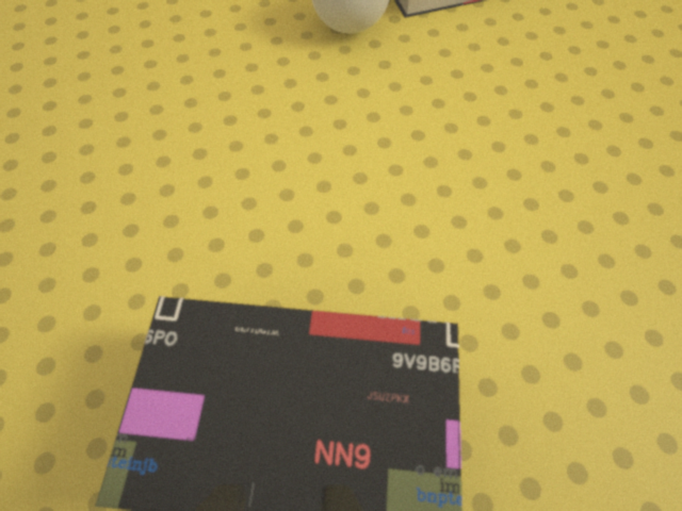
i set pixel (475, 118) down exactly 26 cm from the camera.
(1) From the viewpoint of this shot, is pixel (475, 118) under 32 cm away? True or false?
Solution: True.
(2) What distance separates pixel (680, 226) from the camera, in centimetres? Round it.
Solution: About 23 cm.
